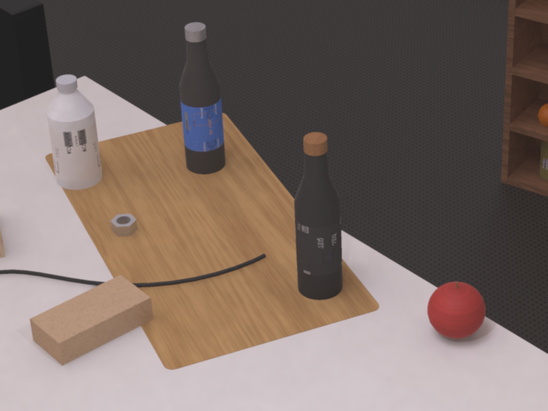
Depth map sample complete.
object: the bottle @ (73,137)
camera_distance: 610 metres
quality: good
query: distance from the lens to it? I think there's been a mix-up: it looks like 2.25 metres, not 610 metres.
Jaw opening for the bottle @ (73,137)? 0.07 metres
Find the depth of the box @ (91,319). 1.96 metres
